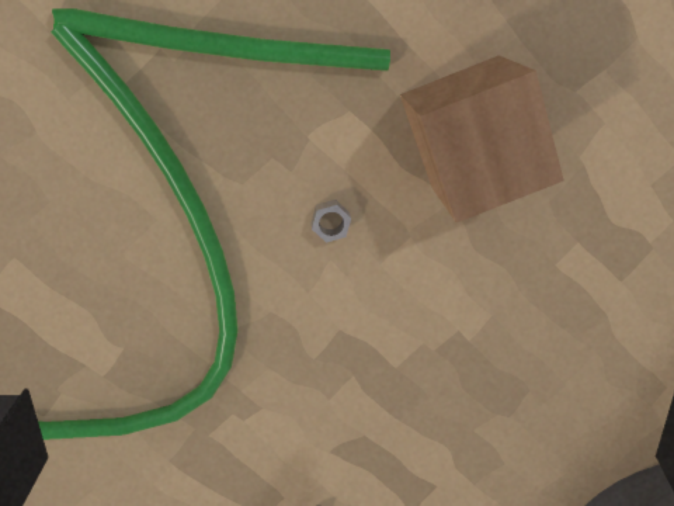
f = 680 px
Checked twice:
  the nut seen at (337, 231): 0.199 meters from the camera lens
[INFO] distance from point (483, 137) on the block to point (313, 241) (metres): 0.063
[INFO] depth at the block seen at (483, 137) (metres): 0.164
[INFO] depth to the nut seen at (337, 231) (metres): 0.199
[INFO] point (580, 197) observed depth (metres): 0.205
